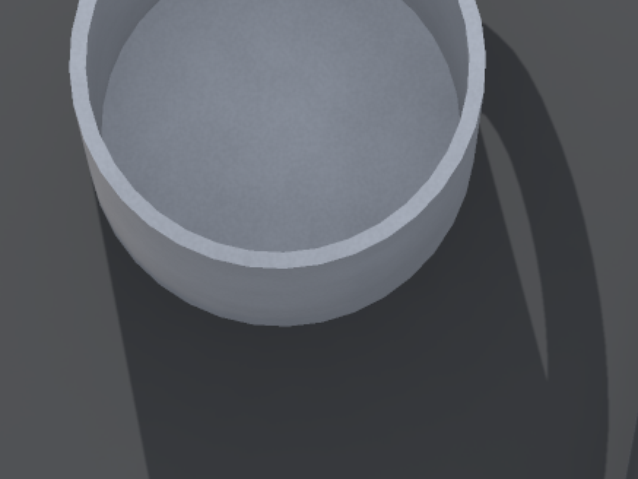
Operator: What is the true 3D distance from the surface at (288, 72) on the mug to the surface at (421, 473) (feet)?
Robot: 0.3 feet
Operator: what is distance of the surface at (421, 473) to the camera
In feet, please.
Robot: 4.1 feet
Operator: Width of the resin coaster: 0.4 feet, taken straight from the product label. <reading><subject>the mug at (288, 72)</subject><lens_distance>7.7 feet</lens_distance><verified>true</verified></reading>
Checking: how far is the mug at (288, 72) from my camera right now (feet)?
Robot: 7.7 feet
